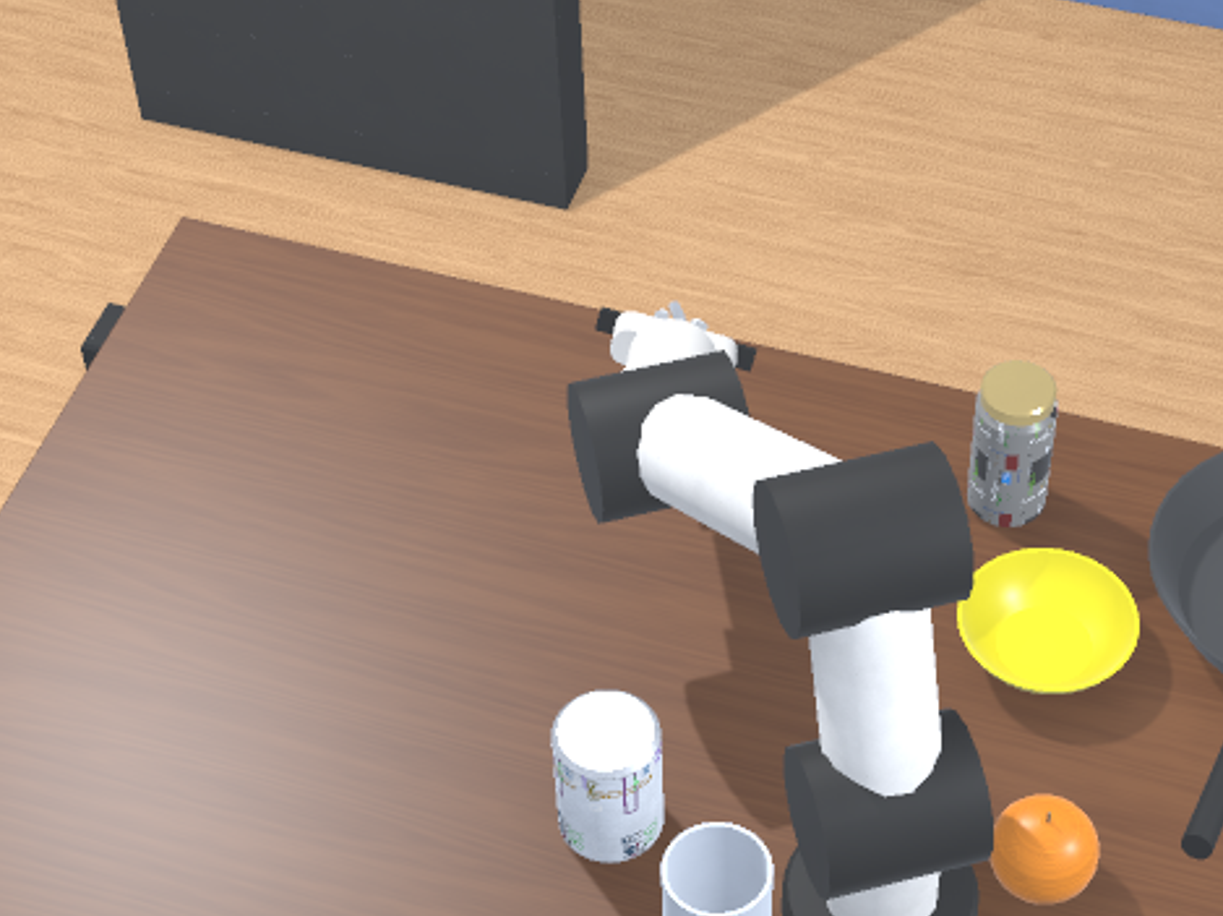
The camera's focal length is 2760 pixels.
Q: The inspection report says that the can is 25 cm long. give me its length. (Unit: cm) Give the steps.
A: Actual size ≈ 25.0 cm (your figure)
So the length is 25.0 cm.
